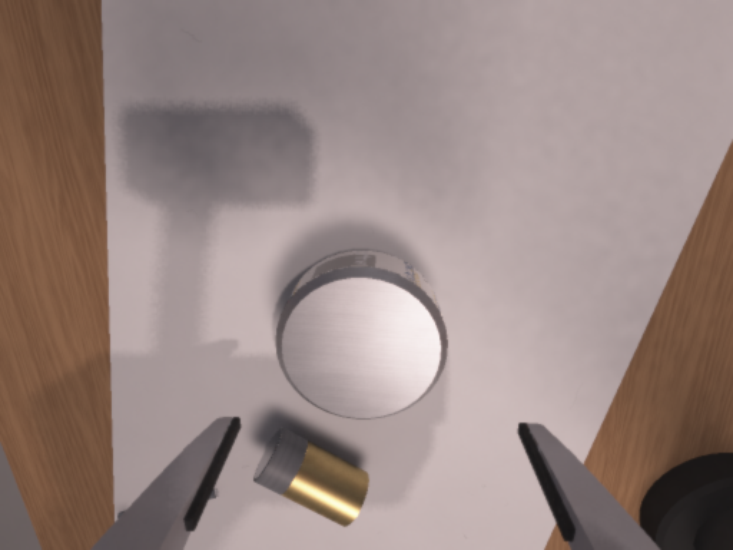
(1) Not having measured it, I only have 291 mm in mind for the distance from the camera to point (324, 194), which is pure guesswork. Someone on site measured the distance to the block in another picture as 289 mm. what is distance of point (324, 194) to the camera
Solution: Approximately 216 mm.
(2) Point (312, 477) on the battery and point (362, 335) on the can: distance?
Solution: Approximately 99 mm.
